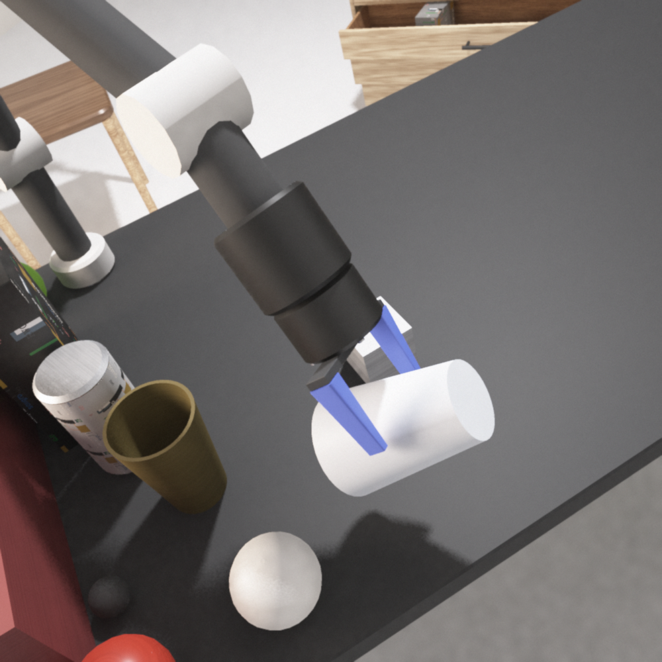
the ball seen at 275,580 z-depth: 44.6 cm
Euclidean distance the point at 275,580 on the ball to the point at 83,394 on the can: 21.3 cm
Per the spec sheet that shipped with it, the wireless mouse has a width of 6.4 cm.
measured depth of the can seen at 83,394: 52.3 cm
